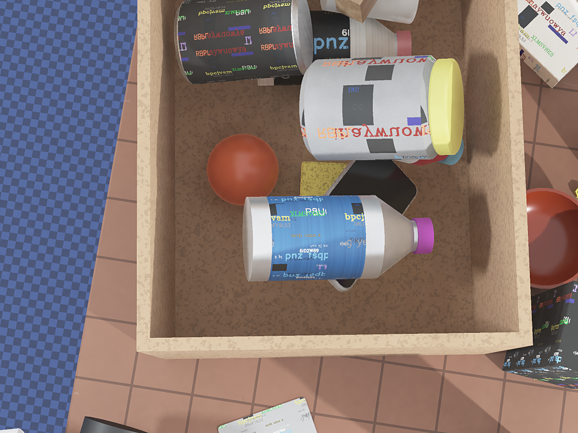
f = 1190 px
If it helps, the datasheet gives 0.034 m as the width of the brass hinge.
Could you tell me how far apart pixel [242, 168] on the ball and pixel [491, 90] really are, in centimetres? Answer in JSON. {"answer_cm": 23.2}
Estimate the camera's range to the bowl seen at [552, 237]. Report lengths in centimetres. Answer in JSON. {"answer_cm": 113.2}
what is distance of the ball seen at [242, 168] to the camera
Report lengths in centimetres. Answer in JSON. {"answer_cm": 107.4}
